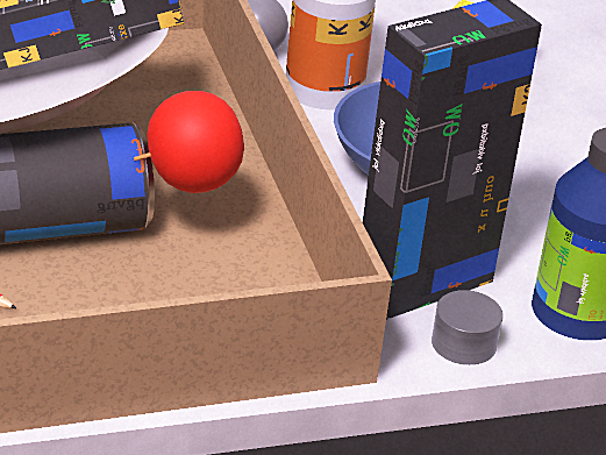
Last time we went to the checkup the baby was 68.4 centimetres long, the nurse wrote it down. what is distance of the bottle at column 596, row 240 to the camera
102 centimetres.
